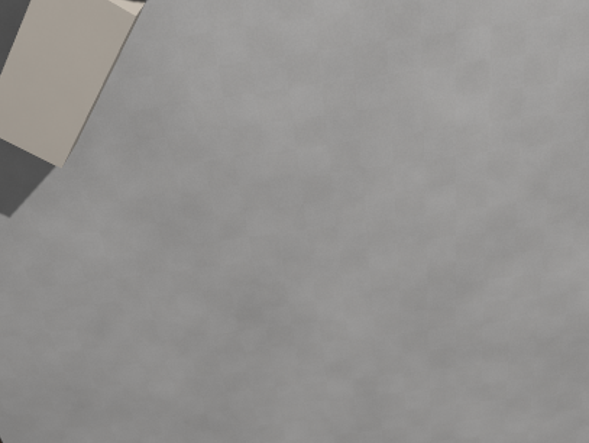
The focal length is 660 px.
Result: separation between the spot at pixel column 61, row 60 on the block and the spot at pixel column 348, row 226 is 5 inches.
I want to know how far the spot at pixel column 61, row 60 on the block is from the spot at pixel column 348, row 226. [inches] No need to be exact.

5 inches.

